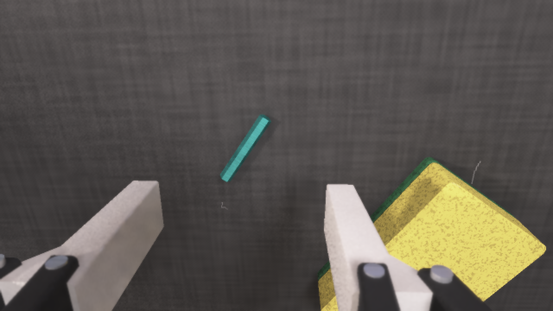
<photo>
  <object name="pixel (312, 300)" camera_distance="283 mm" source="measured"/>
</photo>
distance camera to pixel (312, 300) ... 283 mm
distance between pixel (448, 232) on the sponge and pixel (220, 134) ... 151 mm
